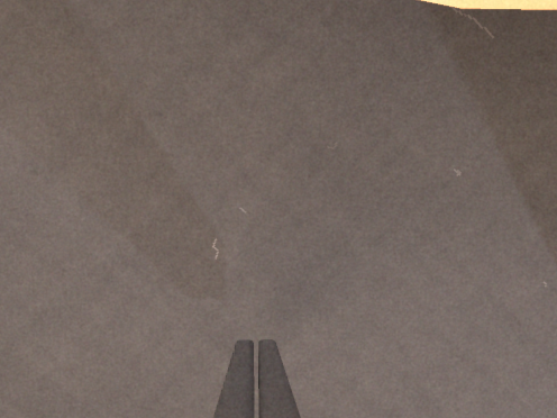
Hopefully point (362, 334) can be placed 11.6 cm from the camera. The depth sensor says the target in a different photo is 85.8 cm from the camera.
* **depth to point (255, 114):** 11.7 cm
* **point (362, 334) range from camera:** 13.8 cm
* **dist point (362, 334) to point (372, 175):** 3.5 cm
